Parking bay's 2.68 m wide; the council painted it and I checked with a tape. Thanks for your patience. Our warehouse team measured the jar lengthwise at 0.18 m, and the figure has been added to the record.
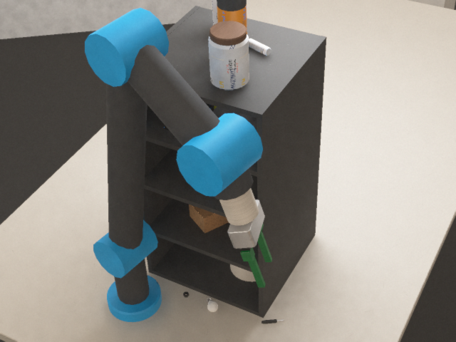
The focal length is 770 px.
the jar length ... 0.18 m
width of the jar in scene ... 0.1 m
